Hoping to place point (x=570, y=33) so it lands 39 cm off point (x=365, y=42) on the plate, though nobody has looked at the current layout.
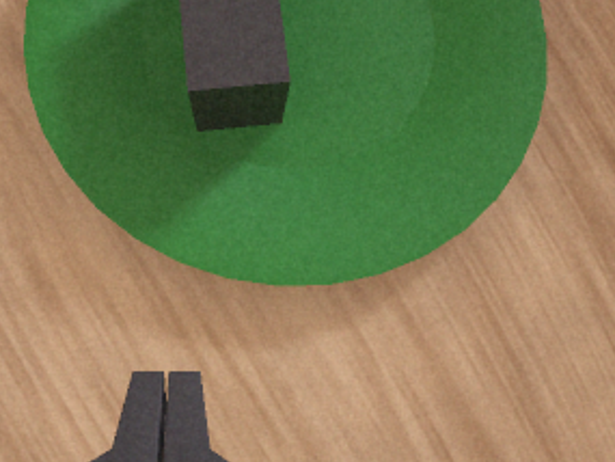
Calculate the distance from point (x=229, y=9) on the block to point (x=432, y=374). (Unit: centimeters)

14 cm

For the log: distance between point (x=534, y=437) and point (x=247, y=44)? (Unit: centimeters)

17 cm

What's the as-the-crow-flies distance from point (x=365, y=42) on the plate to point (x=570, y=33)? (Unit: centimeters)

9 cm

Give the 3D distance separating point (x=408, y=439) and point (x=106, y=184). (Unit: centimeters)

14 cm

